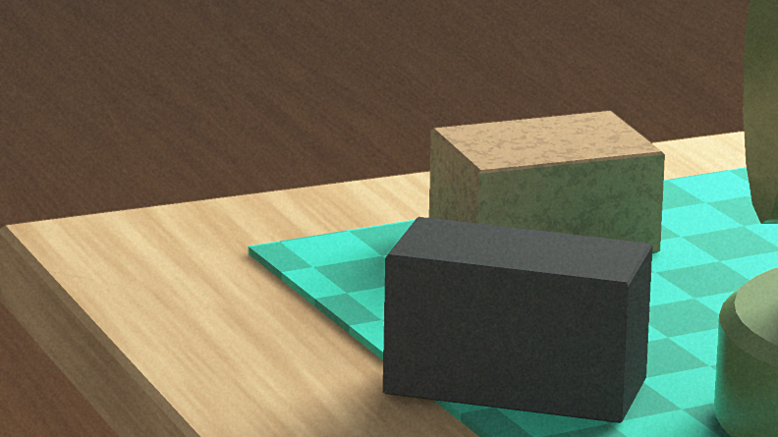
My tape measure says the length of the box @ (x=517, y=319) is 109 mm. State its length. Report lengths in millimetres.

109

